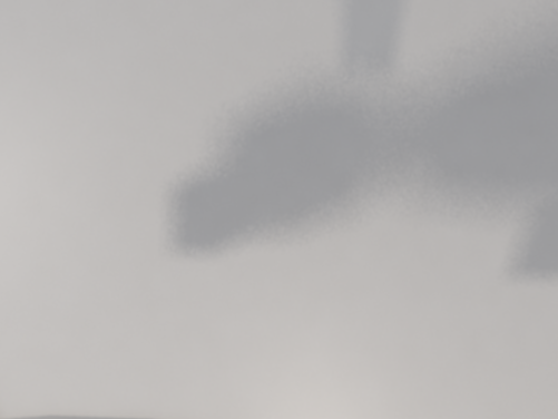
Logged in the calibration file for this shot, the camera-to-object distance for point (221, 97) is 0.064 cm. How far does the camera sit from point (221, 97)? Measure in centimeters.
0.064 cm can't be right. It looks like about 18 cm.
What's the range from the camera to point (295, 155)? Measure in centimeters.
That's 19 cm.
